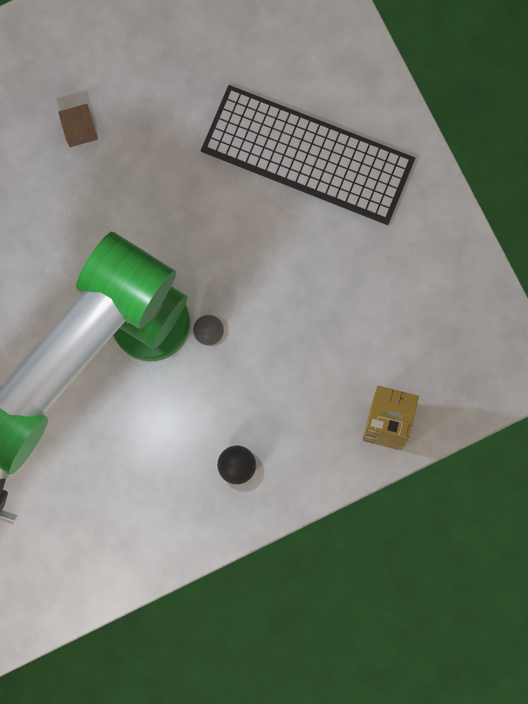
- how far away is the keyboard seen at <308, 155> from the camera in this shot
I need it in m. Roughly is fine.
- 3.1 metres.
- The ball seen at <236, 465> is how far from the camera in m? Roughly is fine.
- 3 metres.
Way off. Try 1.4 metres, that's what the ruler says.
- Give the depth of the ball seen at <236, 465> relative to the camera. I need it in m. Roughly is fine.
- 1.4 metres.
